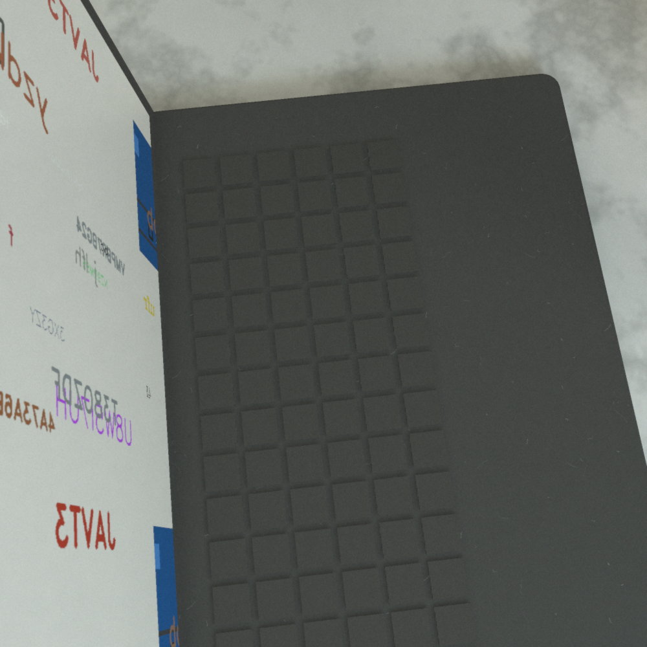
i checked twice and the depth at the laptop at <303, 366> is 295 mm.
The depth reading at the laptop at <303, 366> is 295 mm.
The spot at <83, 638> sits 189 mm from the camera.
